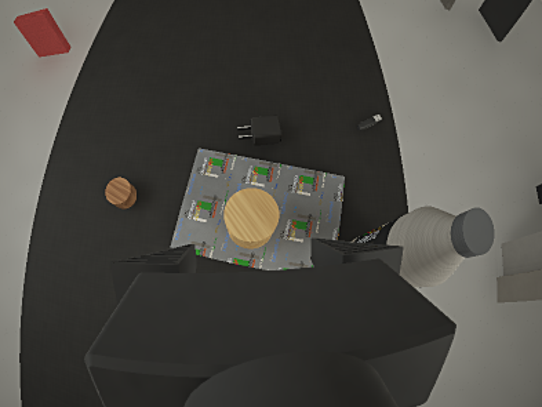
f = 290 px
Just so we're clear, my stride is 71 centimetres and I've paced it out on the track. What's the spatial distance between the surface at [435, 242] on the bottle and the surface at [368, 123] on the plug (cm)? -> approx. 23.9 centimeters
